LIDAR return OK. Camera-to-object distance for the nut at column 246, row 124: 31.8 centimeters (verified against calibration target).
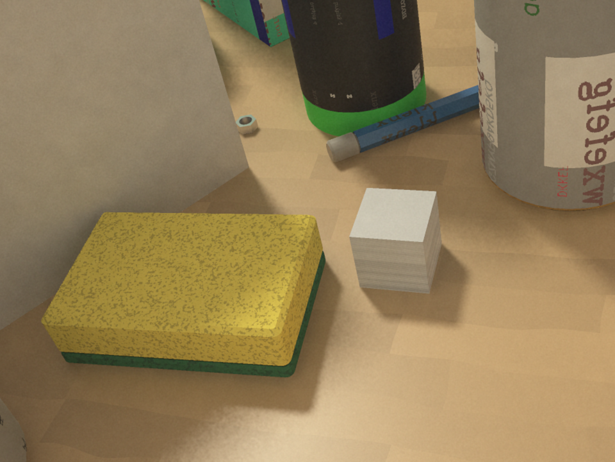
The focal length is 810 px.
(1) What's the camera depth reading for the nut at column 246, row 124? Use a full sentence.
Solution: The nut at column 246, row 124 is at a depth of 31.8 centimeters.
